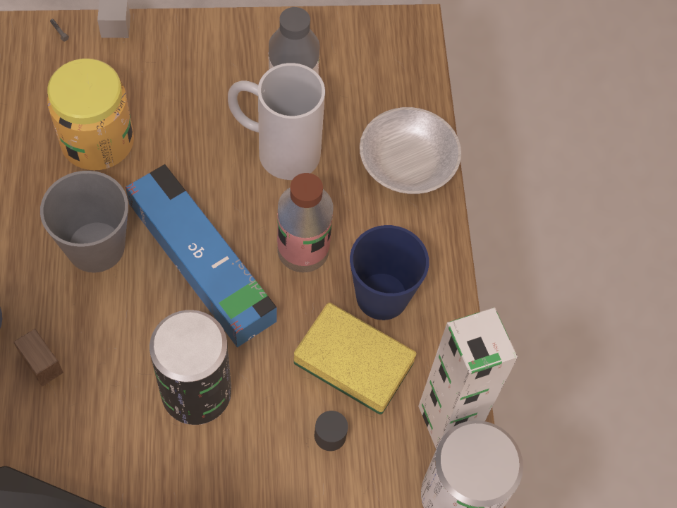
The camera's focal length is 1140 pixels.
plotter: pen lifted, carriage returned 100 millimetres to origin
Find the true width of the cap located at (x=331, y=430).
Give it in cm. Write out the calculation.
Depth: about 103.8 cm
Endpoints: (314, 430), (347, 430)
Apparent span = 347 - 314 = 33 px
Real span = depth * apparent span / focal length = 103.8 * 33 / 1140 = 3.0 cm
